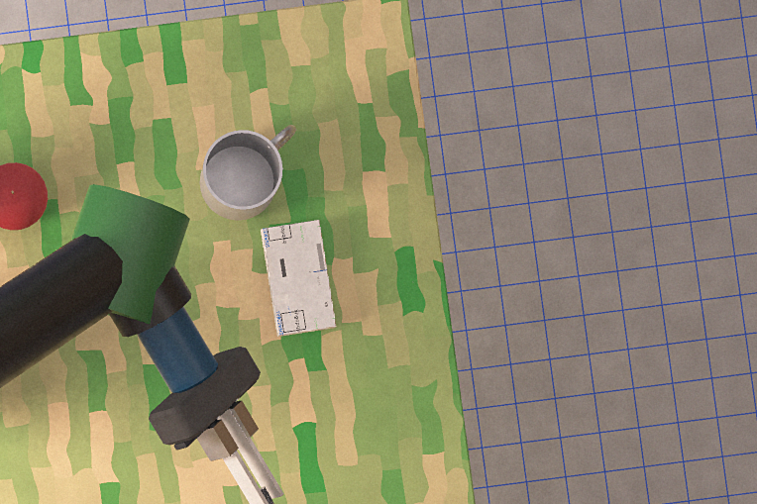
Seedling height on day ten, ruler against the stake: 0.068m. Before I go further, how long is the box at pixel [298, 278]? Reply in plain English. Roughly 0.12m at its longest.
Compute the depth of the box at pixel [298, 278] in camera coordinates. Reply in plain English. I'd estimate 2.81m.
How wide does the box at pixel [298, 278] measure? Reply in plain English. I'd say 0.07m.
